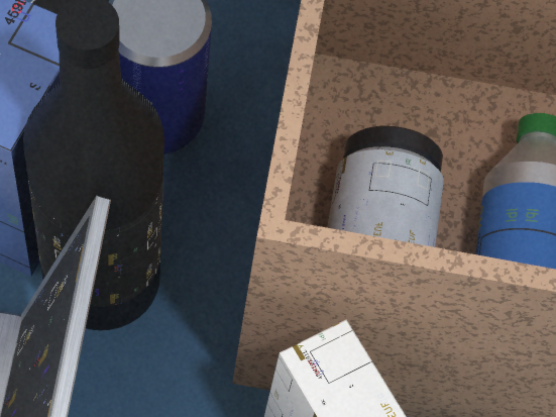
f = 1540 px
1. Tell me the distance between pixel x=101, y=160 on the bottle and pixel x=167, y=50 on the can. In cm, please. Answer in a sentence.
It's about 15.5 cm.
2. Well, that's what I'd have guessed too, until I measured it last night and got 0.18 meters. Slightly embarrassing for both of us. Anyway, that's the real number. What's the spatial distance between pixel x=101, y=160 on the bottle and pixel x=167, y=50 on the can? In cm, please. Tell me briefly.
18 cm
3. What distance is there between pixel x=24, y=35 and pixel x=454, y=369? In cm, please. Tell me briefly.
Straight line: 35.8 cm.
